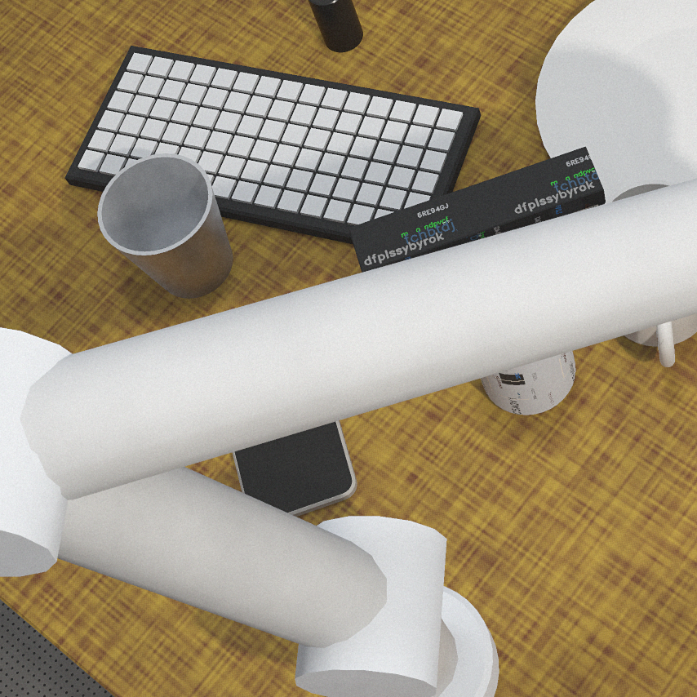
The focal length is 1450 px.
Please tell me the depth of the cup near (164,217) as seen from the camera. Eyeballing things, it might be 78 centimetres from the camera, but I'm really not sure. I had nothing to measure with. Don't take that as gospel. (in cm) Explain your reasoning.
True span ~ 10.5 cm
Opposite edges: (117, 173), (231, 268)
Apparent span = sqrt((231 - 117)**2 + (268 - 173)**2) = 148 px
Distance = focal length * true span / apparent span = 1450 * 10.5 / 148 = 102.9 cm
